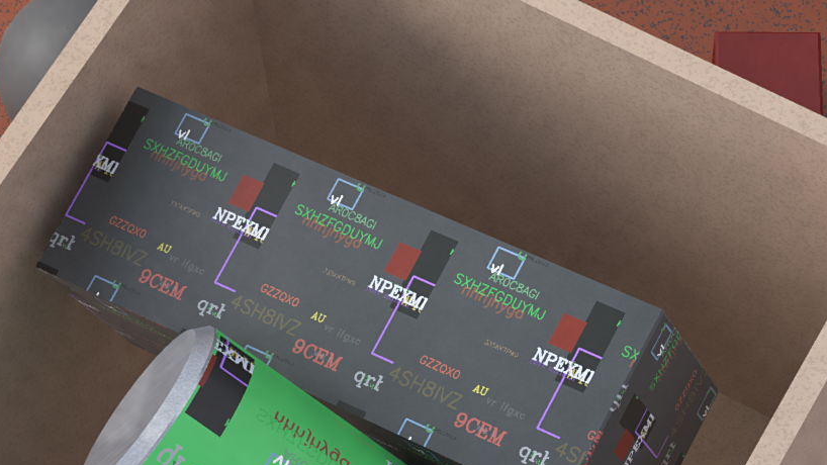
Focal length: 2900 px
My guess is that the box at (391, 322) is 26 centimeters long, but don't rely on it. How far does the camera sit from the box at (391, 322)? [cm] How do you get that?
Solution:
Physical size ≈ 21.0 cm
Edges: (84, 180), (682, 460)
Apparent size = sqrt((682 - 84)^2 + (460 - 180)^2) = 660 px
Depth = focal length * physical size / apparent size = 2900 * 21.0 / 660 = 92.3 cm
